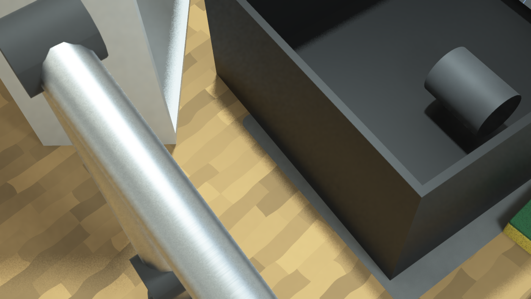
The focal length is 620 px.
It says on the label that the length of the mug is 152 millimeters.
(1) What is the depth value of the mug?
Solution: About 1008 millimeters.
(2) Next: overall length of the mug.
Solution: 152 millimeters.
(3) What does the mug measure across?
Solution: About 93 millimeters.
